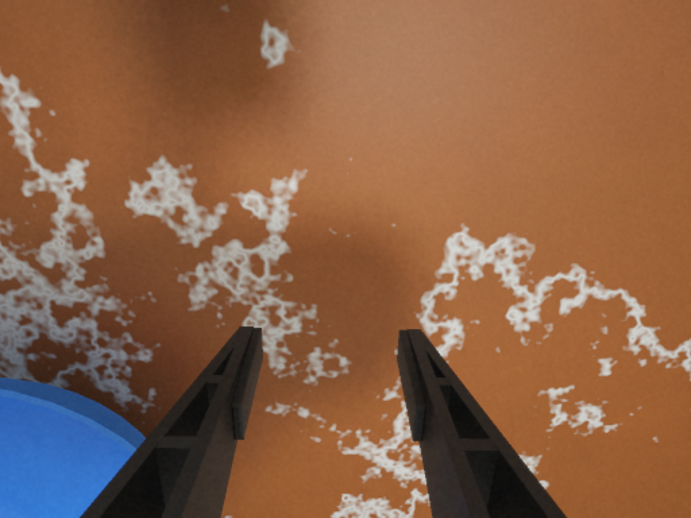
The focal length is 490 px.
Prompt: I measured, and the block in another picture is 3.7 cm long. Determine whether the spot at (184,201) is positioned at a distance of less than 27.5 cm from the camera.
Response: yes

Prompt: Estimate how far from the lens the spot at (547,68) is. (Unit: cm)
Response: around 17 cm

